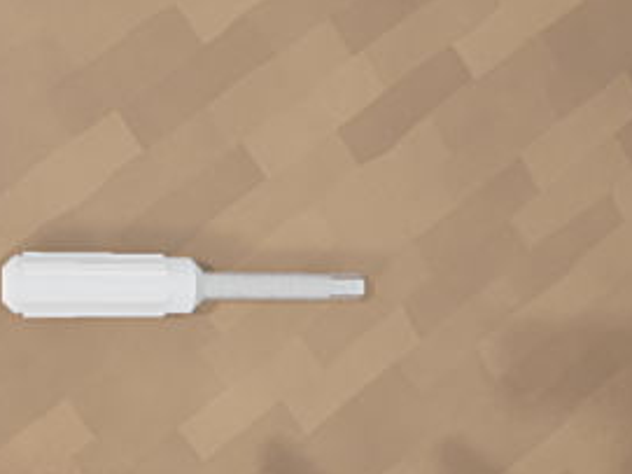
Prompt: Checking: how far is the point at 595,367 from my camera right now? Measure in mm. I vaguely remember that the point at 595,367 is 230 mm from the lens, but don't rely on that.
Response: 260

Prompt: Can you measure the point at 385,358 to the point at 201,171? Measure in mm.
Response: 76

